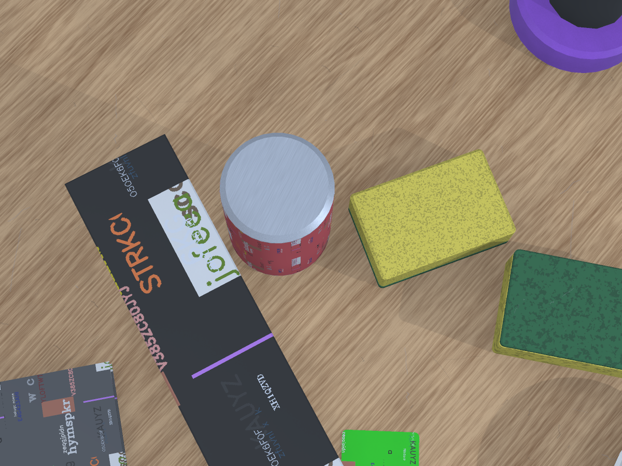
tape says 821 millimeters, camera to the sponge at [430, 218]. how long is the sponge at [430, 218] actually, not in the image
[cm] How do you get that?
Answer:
Distance from the camera ≈ 82.1 cm, as given
Opposite edges: (361, 243), (500, 192)
Apparent size = √((500 − 361)² + (243 − 192)²) = 148 px
Focal length ≈ 1160 px
Actual size = distance from the camera × apparent size / focal length = 82.1 × 148 / 1160 = 10.5 cm
